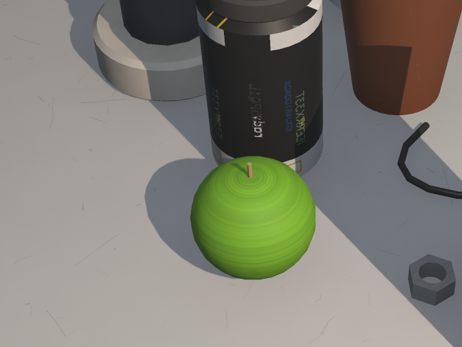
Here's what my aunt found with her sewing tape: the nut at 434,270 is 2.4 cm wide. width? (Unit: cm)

2.4 cm

